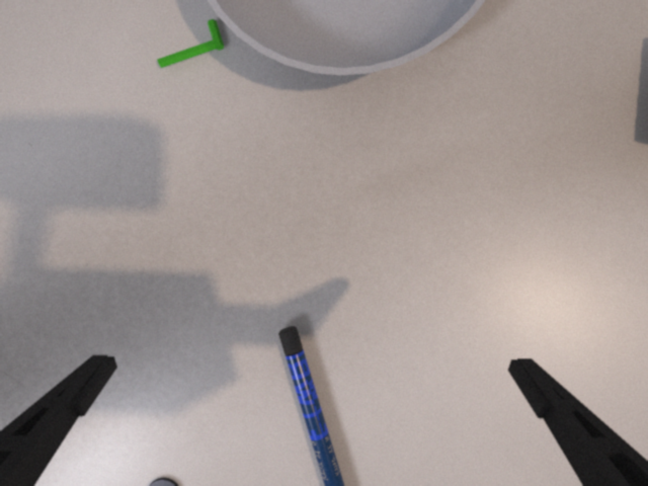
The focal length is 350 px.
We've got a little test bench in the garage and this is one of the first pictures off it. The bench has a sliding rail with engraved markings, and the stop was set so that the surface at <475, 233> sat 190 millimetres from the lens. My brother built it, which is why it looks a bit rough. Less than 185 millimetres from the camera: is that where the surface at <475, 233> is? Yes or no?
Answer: No.
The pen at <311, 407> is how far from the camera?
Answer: 184 millimetres.
